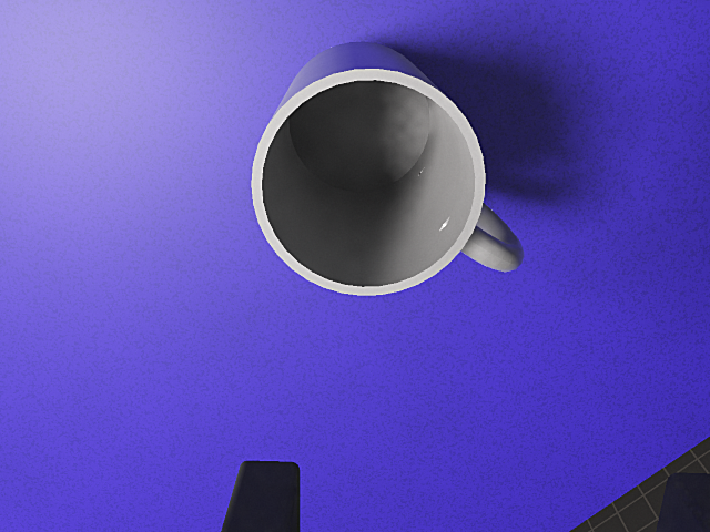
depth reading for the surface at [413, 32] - 277 millimeters
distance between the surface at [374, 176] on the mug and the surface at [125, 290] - 135 millimeters
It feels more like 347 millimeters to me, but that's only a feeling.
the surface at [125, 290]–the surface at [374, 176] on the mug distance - 135 millimeters
